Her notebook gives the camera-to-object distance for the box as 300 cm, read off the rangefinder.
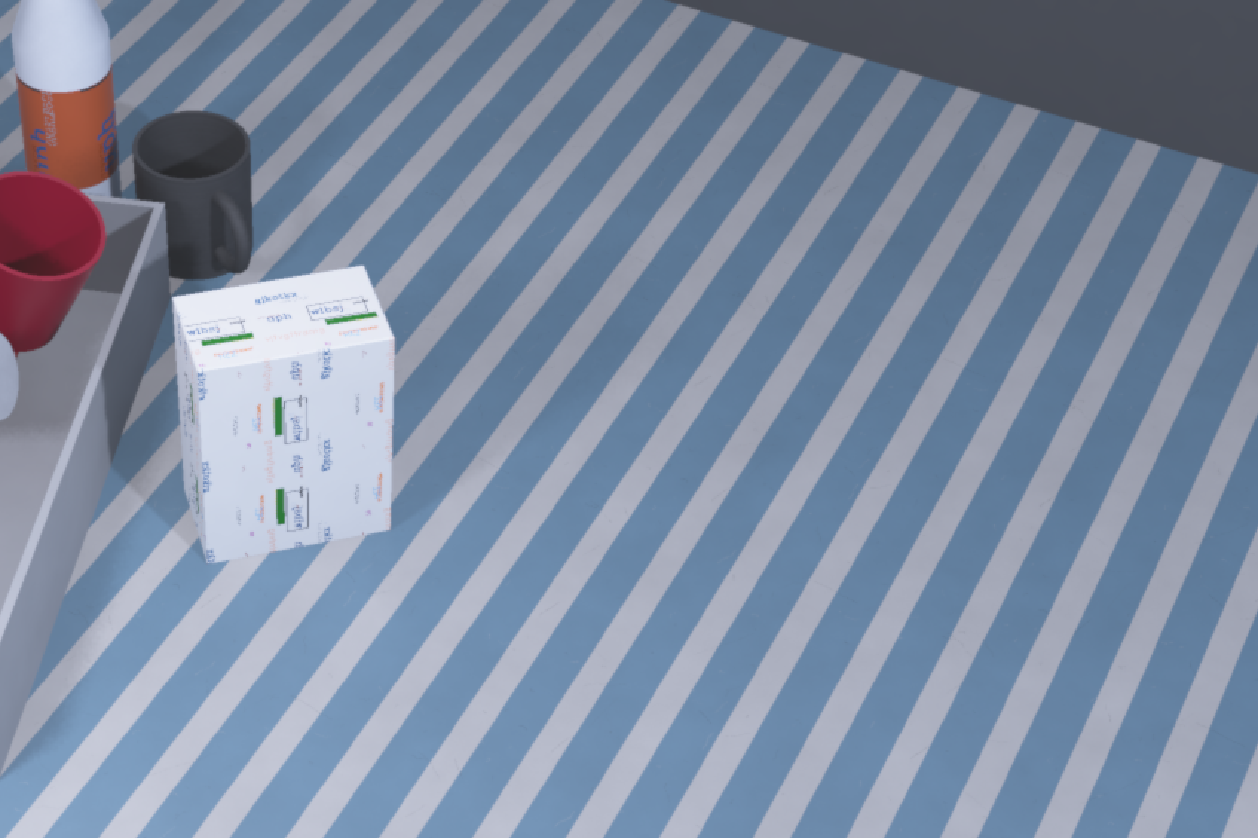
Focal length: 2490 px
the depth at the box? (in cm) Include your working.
Distance ~ 300.0 cm (as stated)
No estimate is needed, so the answer is 300.0 cm.
